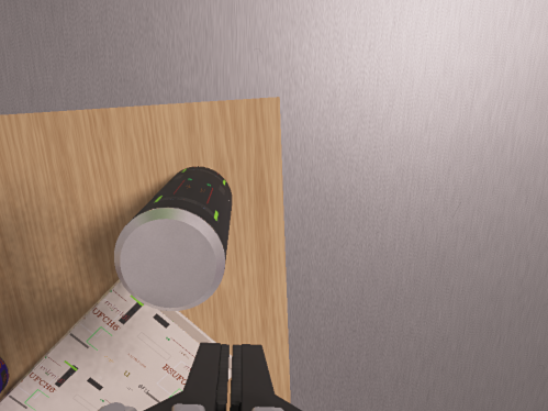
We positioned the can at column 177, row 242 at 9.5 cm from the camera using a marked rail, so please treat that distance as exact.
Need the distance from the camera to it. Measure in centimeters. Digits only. 9.5
